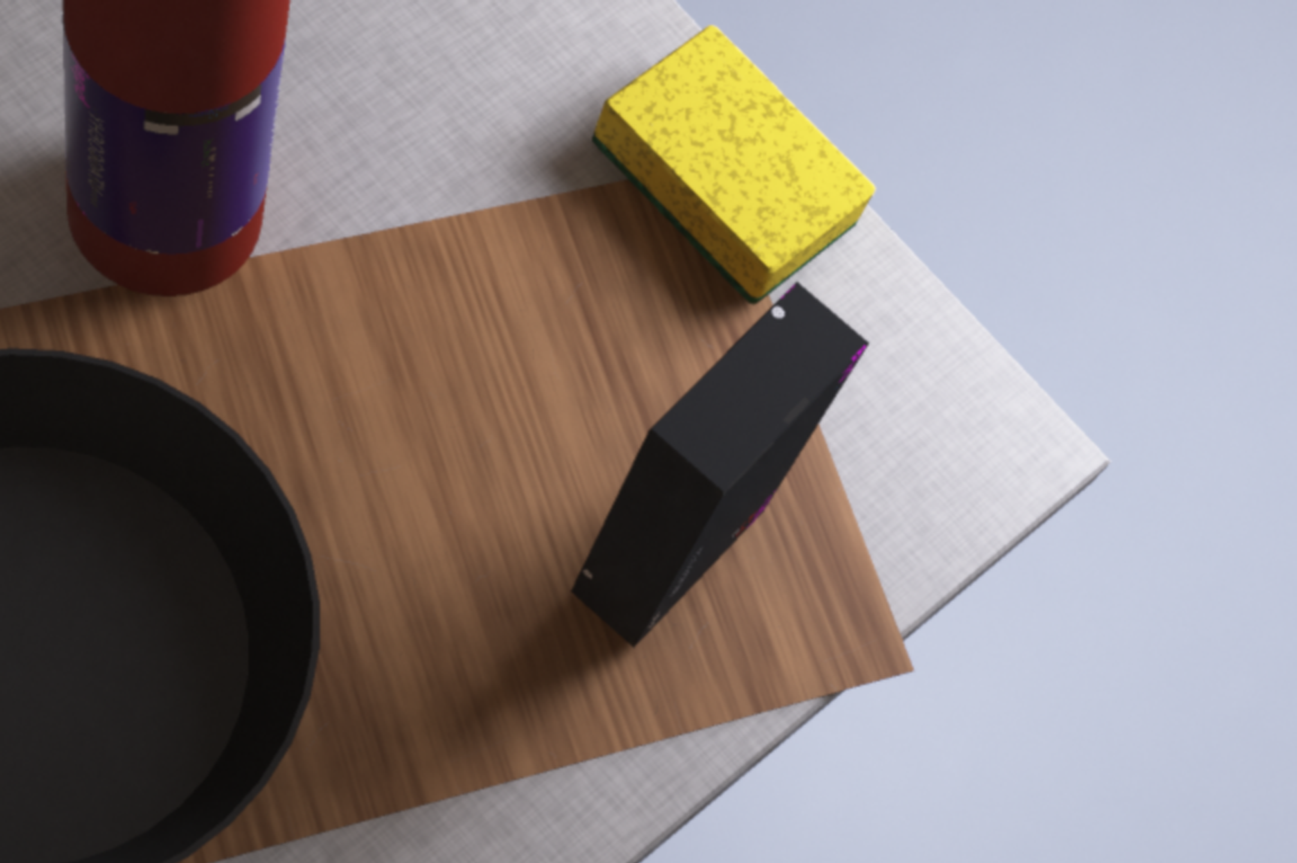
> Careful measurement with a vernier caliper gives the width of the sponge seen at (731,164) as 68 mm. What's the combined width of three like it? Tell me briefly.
That would be 204 mm.
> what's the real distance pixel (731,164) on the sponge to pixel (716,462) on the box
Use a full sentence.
The direct distance between pixel (731,164) on the sponge and pixel (716,462) on the box works out to 222 mm.
